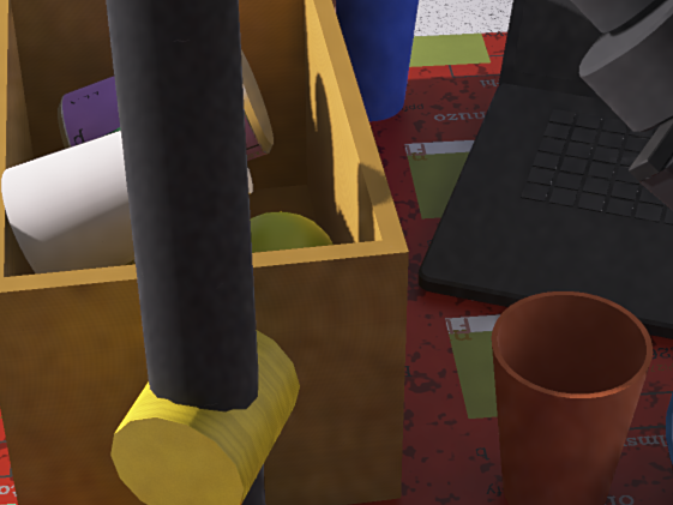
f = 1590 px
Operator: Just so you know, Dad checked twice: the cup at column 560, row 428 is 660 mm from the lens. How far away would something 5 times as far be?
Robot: 3300 mm
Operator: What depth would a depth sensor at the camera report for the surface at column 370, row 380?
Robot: 675 mm
